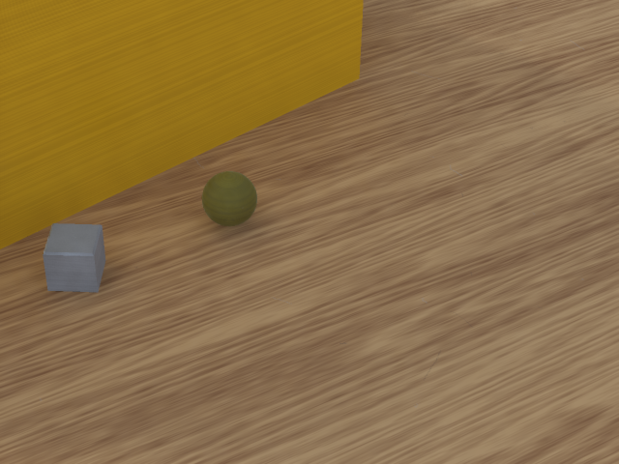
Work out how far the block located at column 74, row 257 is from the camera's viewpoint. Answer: 80.5 centimeters
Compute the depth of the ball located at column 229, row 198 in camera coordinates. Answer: 85.9 centimeters
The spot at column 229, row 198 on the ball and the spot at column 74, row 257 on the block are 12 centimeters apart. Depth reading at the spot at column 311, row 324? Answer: 81 centimeters
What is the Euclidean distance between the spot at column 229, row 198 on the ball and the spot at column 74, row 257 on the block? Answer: 12 centimeters
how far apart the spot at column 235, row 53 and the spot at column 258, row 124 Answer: 7.7 centimeters
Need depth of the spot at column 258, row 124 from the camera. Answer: 99.9 centimeters
